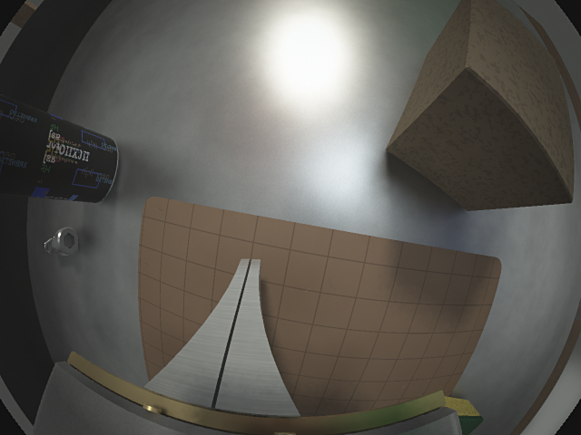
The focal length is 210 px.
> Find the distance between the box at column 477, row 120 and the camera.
4.2 cm
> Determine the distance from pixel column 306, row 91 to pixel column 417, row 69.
8.1 cm
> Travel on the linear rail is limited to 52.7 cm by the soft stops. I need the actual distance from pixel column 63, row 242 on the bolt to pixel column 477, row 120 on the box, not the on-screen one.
26.3 cm
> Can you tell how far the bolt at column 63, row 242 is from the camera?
10.5 cm
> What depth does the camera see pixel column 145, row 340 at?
11.4 cm
